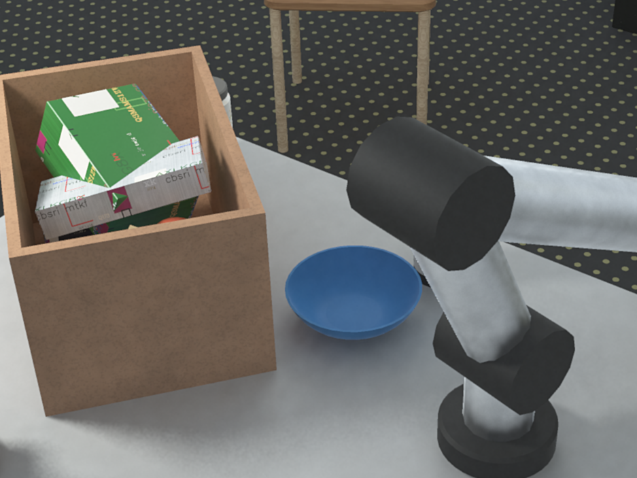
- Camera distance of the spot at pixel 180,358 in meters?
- 1.35m
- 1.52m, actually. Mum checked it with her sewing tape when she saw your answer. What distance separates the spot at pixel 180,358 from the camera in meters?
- 1.52m
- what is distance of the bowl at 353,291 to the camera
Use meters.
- 1.69m
